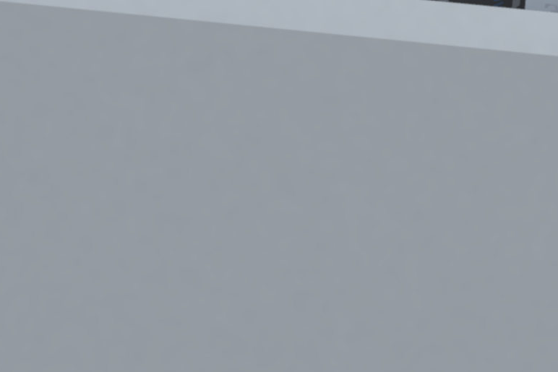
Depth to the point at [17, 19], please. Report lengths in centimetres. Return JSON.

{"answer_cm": 78.2}

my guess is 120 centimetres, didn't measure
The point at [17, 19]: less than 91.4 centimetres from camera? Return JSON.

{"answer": true}

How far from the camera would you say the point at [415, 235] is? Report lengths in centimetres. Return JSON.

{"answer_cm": 80.3}

